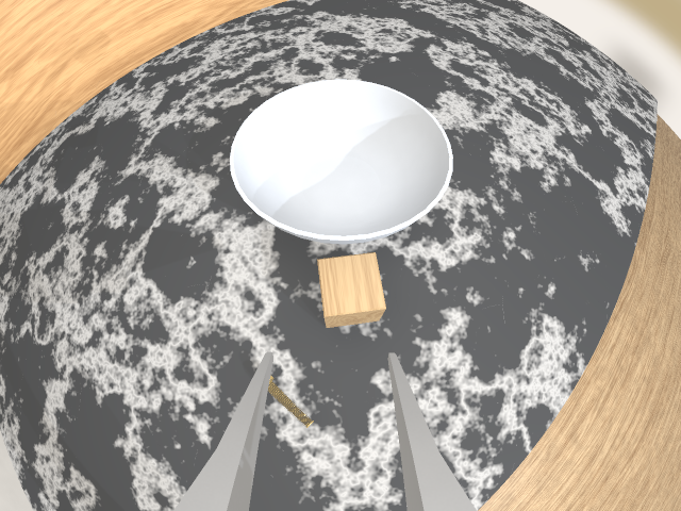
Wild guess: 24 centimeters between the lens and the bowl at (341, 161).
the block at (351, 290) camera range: 19 centimeters
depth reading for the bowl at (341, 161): 28 centimeters
